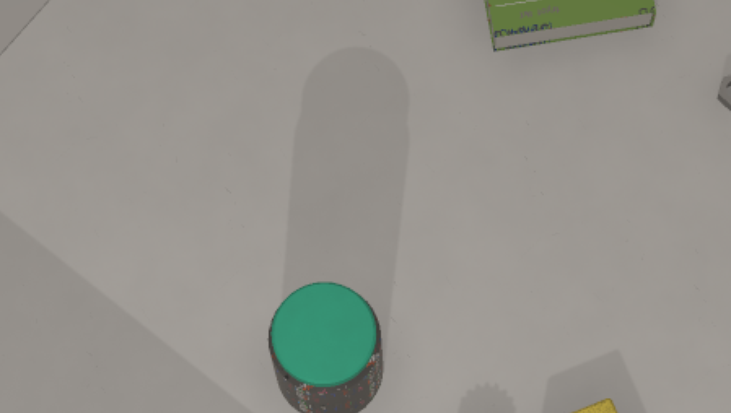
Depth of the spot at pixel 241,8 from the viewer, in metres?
2.21 m
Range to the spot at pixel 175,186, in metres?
2.16 m
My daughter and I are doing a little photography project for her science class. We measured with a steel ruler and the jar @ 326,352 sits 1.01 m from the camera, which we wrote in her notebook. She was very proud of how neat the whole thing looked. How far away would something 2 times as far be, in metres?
2.02 m
